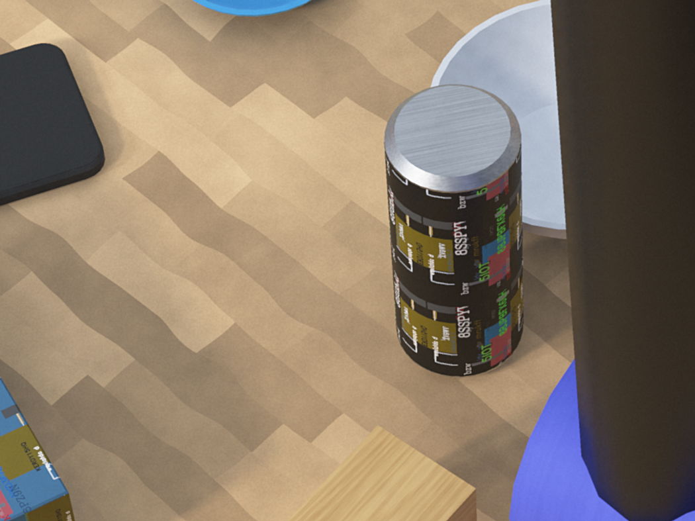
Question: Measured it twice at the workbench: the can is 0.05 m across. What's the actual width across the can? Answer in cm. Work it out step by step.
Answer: Real span = 5.0 cm (as stated)
There's nothing to calculate: the width is 5.0 cm.
